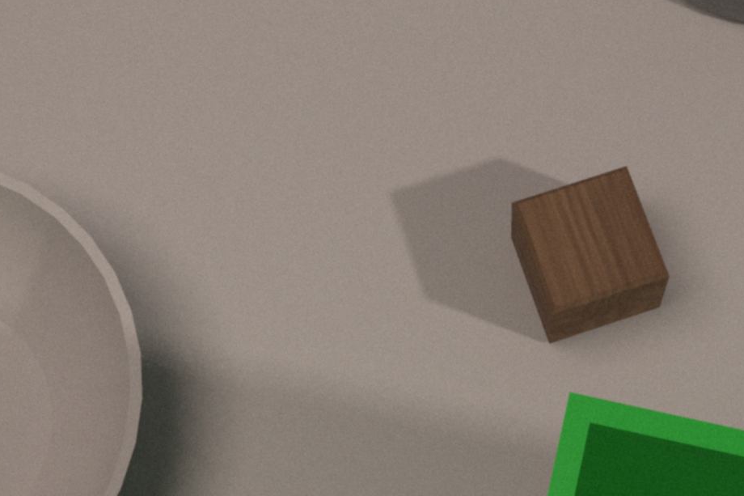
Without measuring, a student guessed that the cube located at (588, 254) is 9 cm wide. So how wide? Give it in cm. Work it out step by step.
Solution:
Depth ≈ 45.8 cm
Endpoints: (525, 275), (652, 232)
Span in pixels = √((652 - 525)² + (275 - 232)²) = 134 px
Focal length ≈ 1750 px
True span = depth · span in pixels / focal length = 45.8 · 134 / 1750 = 3.5 cm
